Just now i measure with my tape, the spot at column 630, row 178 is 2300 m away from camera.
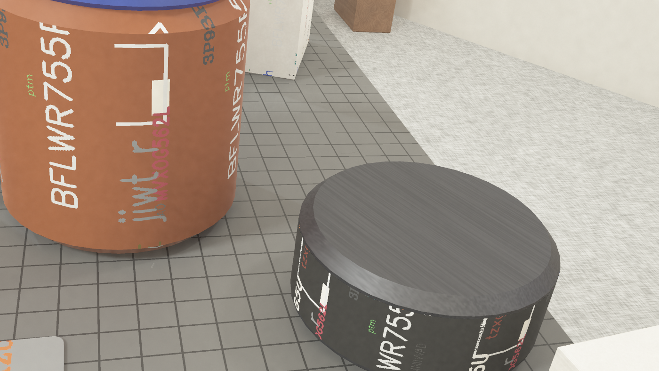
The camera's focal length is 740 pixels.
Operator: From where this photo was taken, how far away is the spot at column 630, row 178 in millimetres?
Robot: About 2272 millimetres, going by the photo. Is 2300 m a typo?
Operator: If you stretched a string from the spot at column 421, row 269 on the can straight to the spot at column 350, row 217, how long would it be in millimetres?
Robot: 31 millimetres
